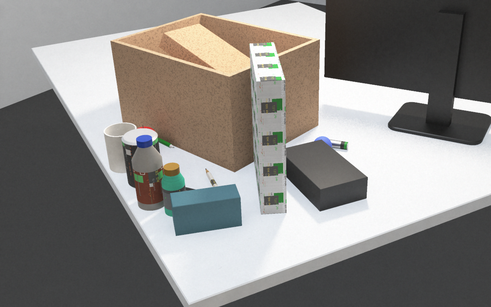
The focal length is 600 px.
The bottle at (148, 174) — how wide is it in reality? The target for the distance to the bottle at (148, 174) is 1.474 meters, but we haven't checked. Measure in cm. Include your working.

Depth ≈ 115.3 cm
Opposite edges: (133, 174), (163, 170)
Size in pixels = √((163 − 133)² + (174 − 170)²) = 30 px
True size = depth × size in pixels ÷ focal length = 115.3 × 30 ÷ 600 = 5.8 cm
